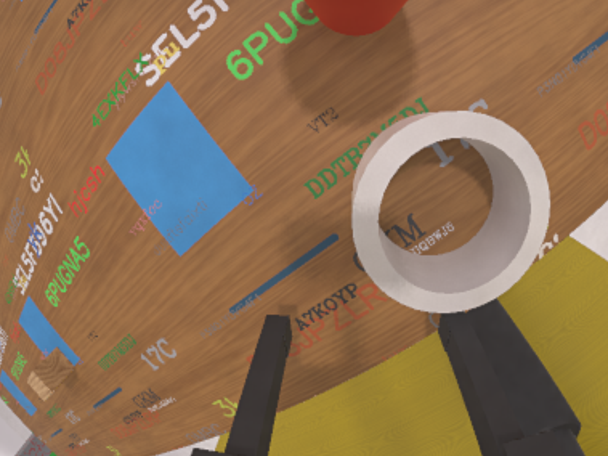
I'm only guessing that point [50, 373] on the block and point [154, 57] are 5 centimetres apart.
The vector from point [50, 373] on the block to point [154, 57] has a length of 33 centimetres.
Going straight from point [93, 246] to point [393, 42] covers 26 centimetres.
